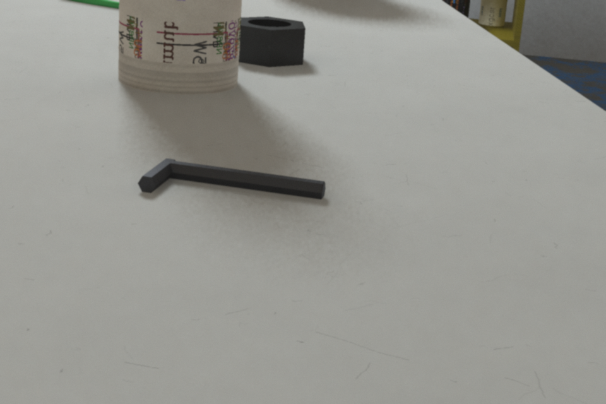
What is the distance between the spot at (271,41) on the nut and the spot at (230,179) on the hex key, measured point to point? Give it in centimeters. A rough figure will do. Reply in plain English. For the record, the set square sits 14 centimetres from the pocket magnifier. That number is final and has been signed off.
Approximately 22 centimetres.

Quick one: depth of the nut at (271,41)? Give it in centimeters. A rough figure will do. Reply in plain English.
Maybe 60 centimetres.

